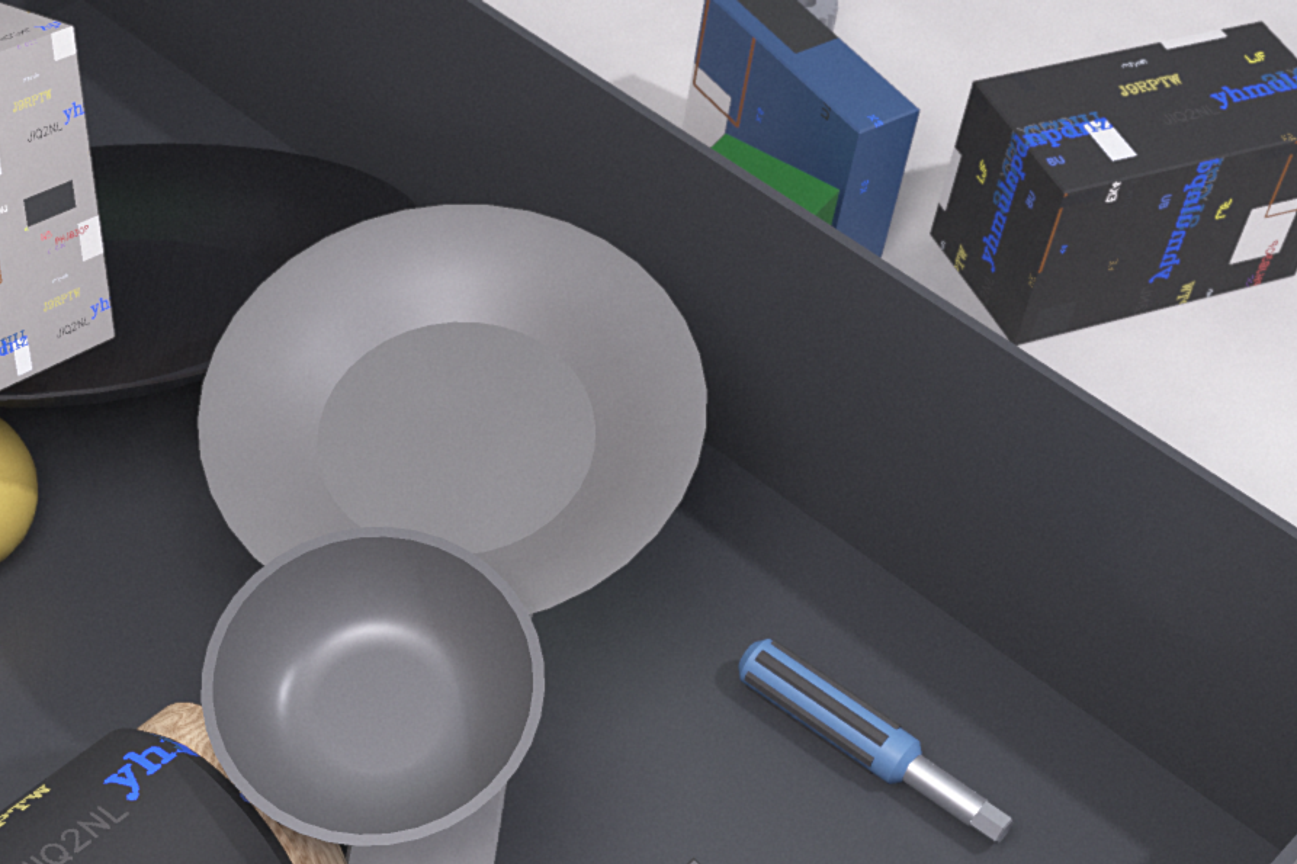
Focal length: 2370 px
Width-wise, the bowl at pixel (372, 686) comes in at 4 inches.
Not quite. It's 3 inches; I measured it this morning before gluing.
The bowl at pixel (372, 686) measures 3 inches across.
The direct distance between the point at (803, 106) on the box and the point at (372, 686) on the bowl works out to 11 inches.
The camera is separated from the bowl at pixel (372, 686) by 22 inches.
